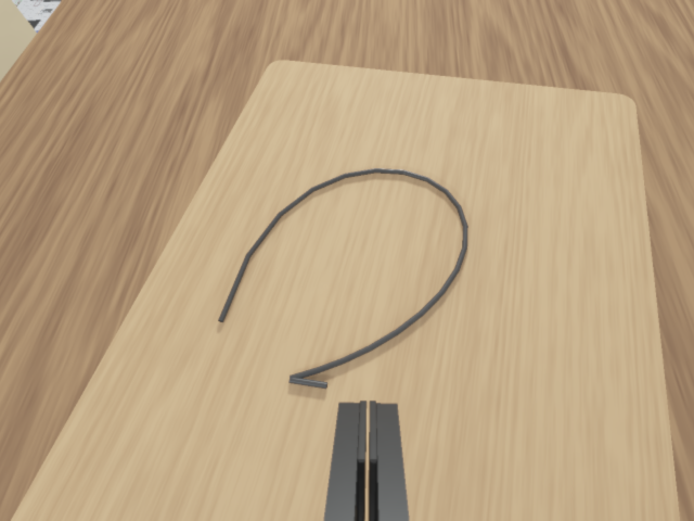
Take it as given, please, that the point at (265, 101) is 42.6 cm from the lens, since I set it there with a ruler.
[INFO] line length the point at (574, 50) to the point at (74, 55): 57.1 cm
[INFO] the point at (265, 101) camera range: 42.6 cm
